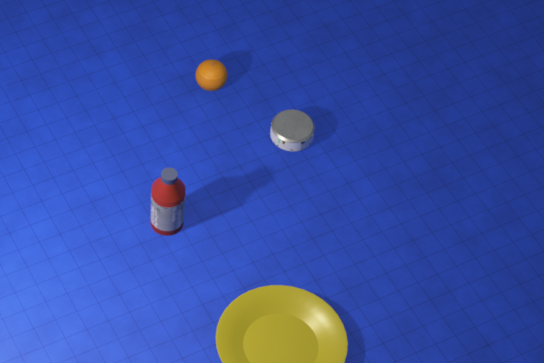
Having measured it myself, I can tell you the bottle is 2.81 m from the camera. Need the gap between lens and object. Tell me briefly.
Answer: According to the information above, 2.81 m.
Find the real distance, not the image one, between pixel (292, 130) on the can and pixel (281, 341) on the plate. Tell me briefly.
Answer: Straight line: 0.46 m.
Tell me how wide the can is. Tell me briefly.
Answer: 0.08 m
